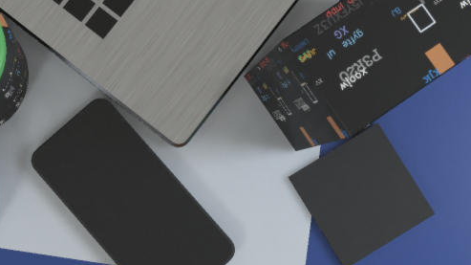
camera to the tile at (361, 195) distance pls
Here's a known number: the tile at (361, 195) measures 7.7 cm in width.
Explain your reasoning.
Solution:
True size: about 7.7 cm, as given
Edge pixels: (316, 223), (405, 168)
Size in pixels = sqrt((405 - 316)^2 + (223 - 168)^2) = 105 px
Focal length: about 970 px
Distance = focal length * true size / size in pixels = 970 * 7.7 / 105 = 71.1 cm
